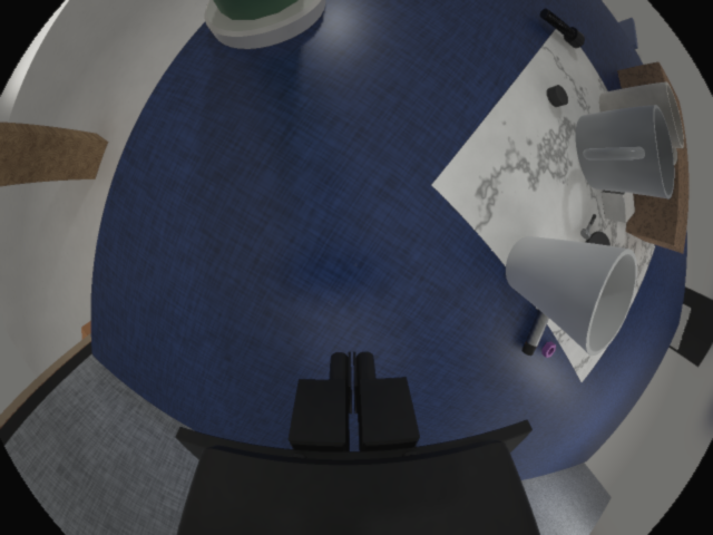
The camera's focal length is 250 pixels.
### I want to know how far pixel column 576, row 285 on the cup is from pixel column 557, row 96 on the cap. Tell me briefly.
Just about 17.3 cm.

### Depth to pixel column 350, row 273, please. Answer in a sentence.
The camera is 16.5 cm from pixel column 350, row 273.

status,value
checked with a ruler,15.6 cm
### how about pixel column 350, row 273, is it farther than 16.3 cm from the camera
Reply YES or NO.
NO

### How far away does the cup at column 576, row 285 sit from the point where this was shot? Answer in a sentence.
It's 9.4 cm away.

